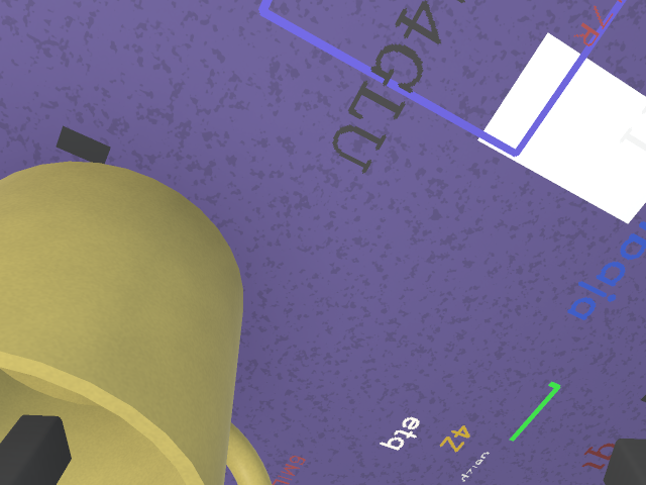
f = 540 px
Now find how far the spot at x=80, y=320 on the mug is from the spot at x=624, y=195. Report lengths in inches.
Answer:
6.3 inches.
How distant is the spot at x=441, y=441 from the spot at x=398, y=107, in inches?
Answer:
5.3 inches.
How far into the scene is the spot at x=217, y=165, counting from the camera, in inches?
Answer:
6.1 inches.
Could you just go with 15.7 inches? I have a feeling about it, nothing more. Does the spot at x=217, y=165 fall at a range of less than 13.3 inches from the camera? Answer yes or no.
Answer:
Yes.
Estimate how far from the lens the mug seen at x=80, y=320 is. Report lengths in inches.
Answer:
3.7 inches.
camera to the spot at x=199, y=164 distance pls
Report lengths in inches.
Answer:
6.1 inches.
